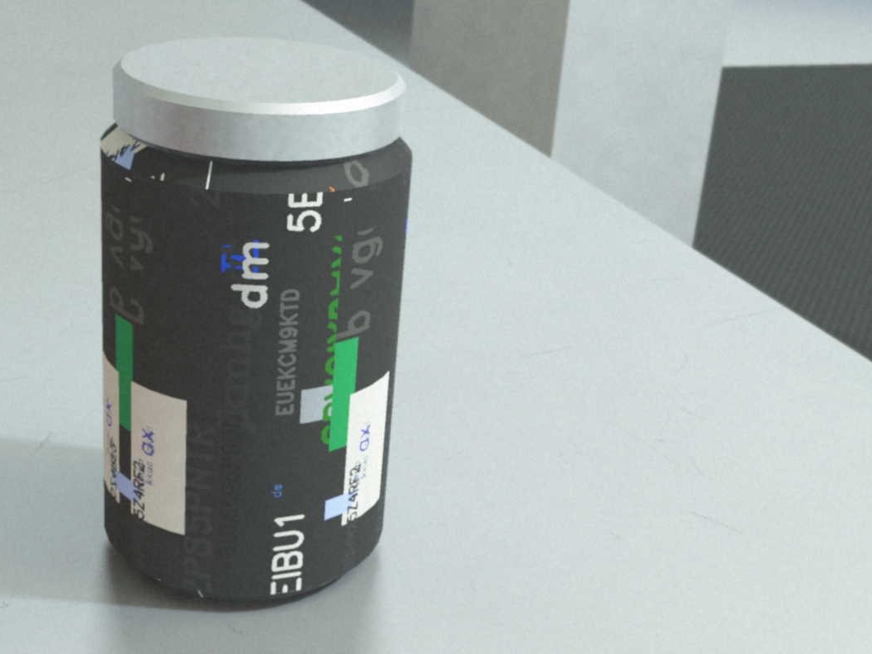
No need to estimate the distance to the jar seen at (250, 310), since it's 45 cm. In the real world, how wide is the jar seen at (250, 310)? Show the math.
Depth: about 45.0 cm, as given
Endpoints: (102, 319), (399, 319)
Apparent size = 399 - 102 = 297 px
Focal length: about 1410 px
Real size = depth * apparent size / focal length = 45.0 * 297 / 1410 = 9.5 cm
